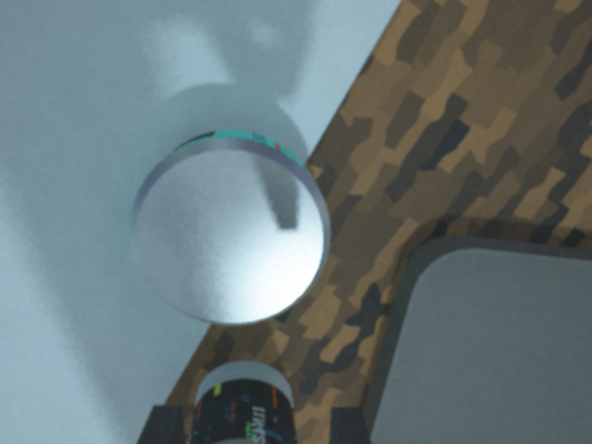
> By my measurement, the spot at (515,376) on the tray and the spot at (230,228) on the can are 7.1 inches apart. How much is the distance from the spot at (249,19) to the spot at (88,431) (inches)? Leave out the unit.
8.8
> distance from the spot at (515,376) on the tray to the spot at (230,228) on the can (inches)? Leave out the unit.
7.1
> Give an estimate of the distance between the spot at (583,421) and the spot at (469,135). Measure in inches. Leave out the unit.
7.3
